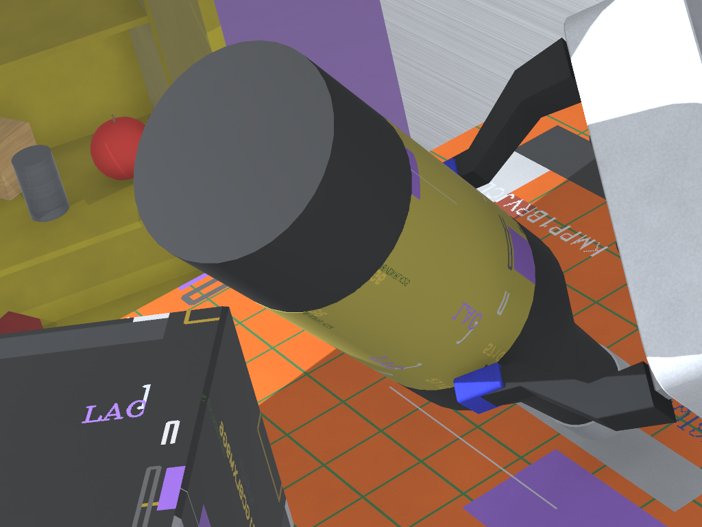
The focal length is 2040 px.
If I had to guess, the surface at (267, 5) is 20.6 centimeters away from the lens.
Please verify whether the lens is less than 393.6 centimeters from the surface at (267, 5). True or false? True
